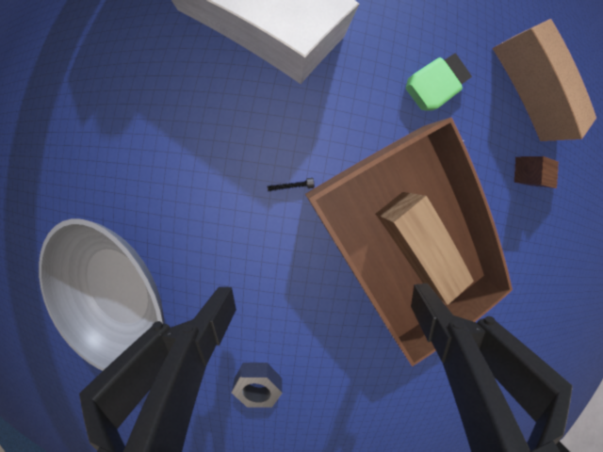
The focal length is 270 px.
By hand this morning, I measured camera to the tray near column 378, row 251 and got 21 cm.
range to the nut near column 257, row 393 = 22.6 cm
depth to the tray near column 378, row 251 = 21 cm
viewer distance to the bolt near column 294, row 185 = 19.5 cm
